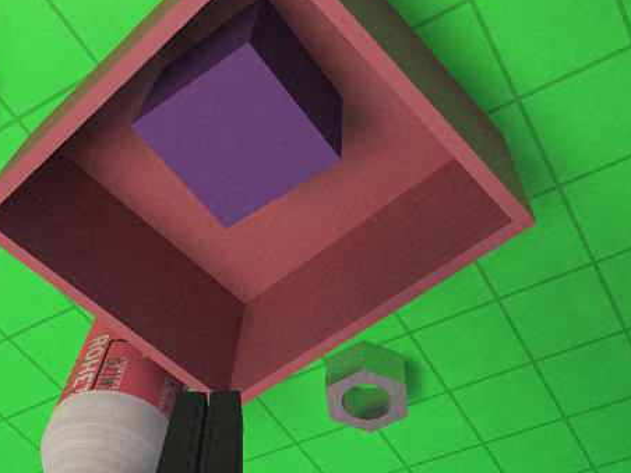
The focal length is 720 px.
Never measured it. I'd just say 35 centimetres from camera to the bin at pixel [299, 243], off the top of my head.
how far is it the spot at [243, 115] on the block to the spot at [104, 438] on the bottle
Close to 13 centimetres.
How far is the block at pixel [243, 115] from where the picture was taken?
I'd say 23.1 centimetres.
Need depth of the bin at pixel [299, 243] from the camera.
The bin at pixel [299, 243] sits about 32.2 centimetres away.
